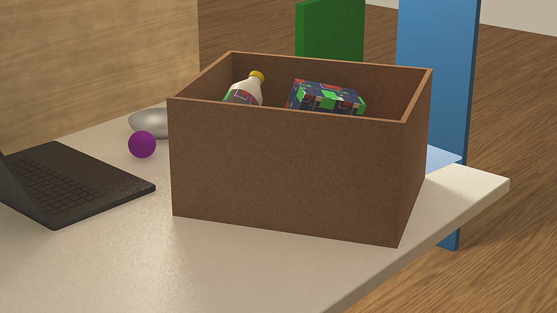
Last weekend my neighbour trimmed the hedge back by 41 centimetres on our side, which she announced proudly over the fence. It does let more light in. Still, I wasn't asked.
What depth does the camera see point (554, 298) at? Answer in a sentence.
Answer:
I'd say 293 centimetres.
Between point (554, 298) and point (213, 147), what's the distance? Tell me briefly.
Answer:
188 centimetres
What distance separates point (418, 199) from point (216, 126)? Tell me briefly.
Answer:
Straight line: 41 centimetres.
